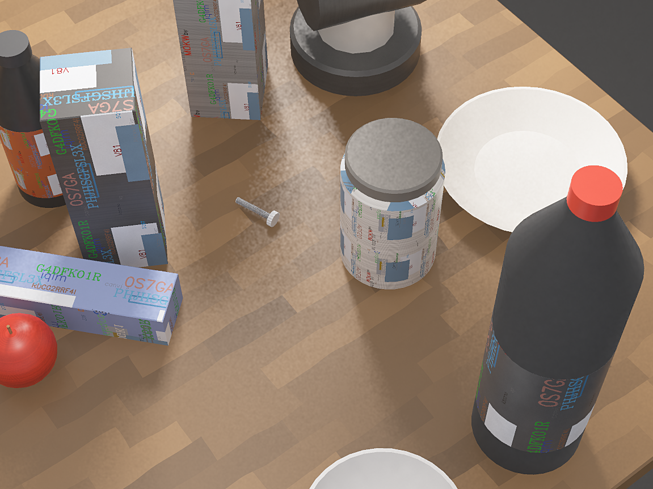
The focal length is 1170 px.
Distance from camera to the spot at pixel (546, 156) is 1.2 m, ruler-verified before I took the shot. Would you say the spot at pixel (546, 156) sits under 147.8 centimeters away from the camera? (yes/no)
yes
